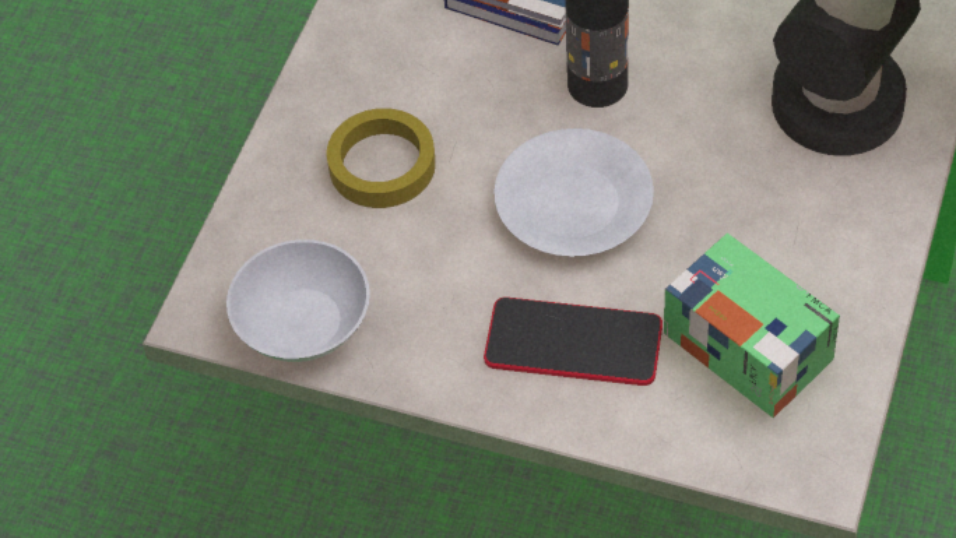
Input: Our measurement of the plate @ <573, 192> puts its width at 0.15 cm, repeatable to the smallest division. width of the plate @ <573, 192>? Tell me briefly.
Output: 0.15 cm can't be right. It looks like about 0.15 m.
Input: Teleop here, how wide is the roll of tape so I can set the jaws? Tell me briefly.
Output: I'd say 0.1 m.
